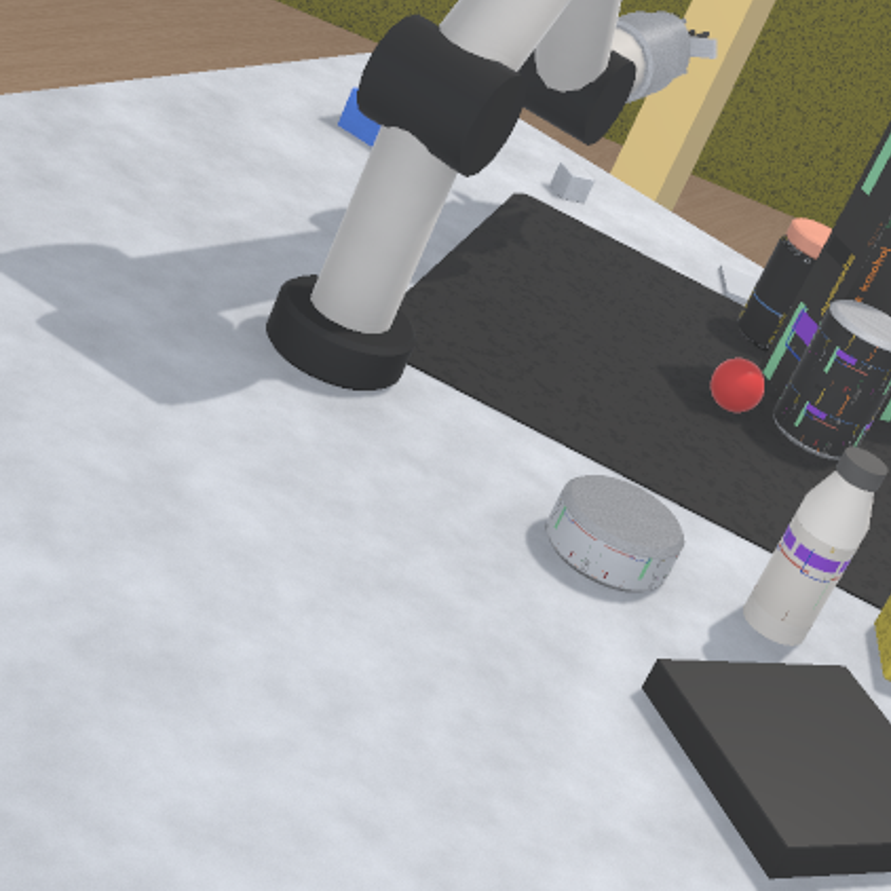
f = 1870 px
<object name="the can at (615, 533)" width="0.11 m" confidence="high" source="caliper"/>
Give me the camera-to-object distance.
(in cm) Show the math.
Physical span = 11.0 cm, as given
Opposite edges: (555, 504), (673, 562)
Span in pixels = sqrt((673 - 555)**2 + (562 - 504)**2) = 131 px
Depth = focal length * physical span / span in pixels = 1870 * 11.0 / 131 = 157.0 cm
